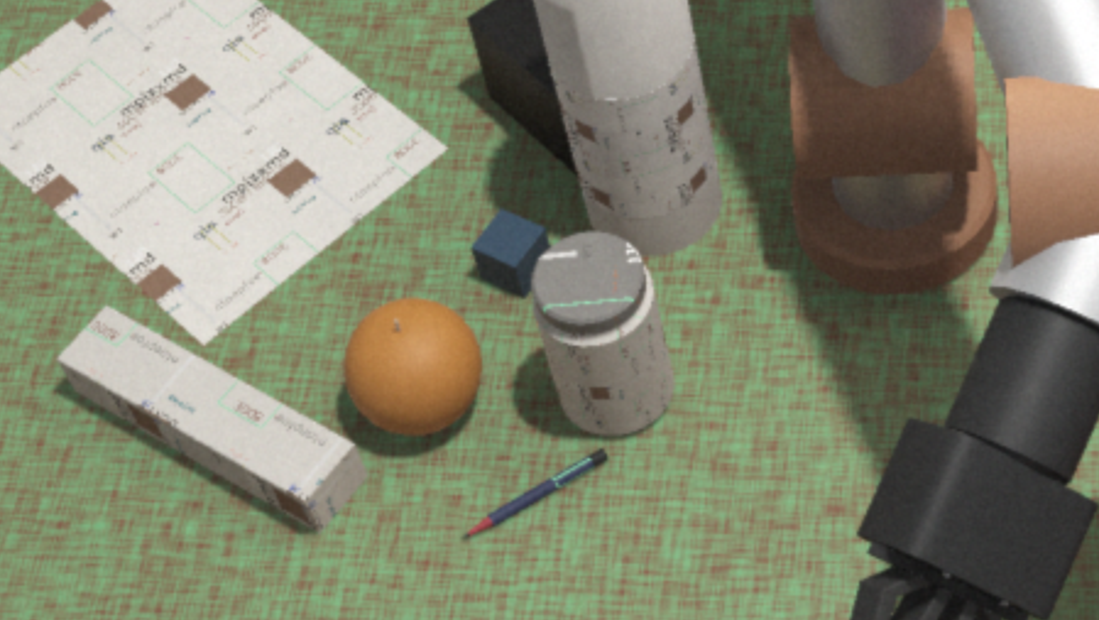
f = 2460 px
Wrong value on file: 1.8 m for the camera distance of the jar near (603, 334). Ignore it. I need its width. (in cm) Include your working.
Depth: about 142.6 cm
Edges: (545, 347), (659, 319)
Span in the image = sqrt((659 - 545)^2 + (347 - 319)^2) = 117 px
Actual span = depth * span in the image / focal length = 142.6 * 117 / 2460 = 6.8 cm
